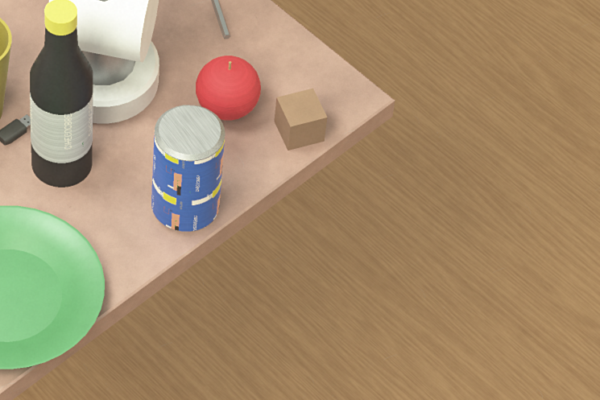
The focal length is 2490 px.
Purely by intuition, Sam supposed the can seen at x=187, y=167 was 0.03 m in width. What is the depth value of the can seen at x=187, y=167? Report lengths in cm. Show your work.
True span ≈ 6.4 cm
Endpoints: (153, 166), (221, 169)
Span in pixels = √((221 − 153)² + (169 − 166)²) = 68 px
Depth = focal length × true span ÷ span in pixels = 2490 × 6.4 ÷ 68 = 234.4 cm
